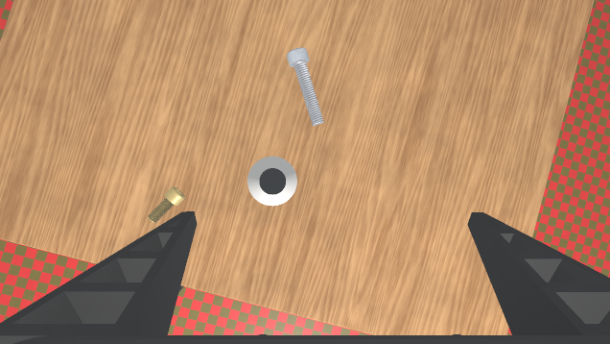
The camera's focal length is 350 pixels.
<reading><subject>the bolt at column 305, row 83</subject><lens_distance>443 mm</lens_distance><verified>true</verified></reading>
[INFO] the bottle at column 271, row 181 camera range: 338 mm
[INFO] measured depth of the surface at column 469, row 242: 482 mm
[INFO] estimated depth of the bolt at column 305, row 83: 443 mm
